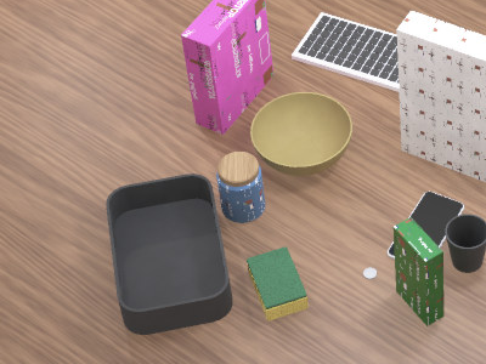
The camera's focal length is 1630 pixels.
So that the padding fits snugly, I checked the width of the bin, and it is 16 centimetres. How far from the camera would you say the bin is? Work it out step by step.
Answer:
Real size = 16.0 cm (as stated)
Endpoints: (113, 264), (222, 244)
Size in pixels = sqrt((222 - 113)^2 + (264 - 244)^2) = 111 px
Depth = focal length * real size / size in pixels = 1630 * 16.0 / 111 = 235.0 cm
